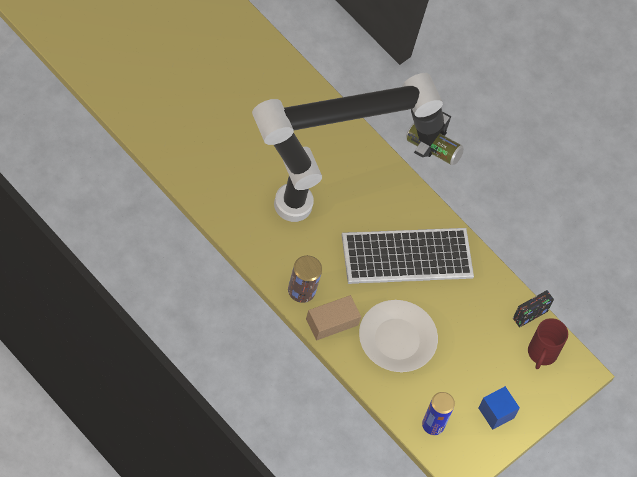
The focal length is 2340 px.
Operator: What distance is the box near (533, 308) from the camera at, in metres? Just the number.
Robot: 5.43
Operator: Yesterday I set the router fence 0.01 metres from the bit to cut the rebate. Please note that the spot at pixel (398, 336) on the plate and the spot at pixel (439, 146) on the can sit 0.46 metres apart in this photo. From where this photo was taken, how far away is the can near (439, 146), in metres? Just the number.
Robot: 5.48
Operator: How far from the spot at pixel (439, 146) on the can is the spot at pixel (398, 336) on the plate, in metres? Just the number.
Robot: 0.46
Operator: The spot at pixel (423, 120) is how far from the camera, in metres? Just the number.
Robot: 5.33
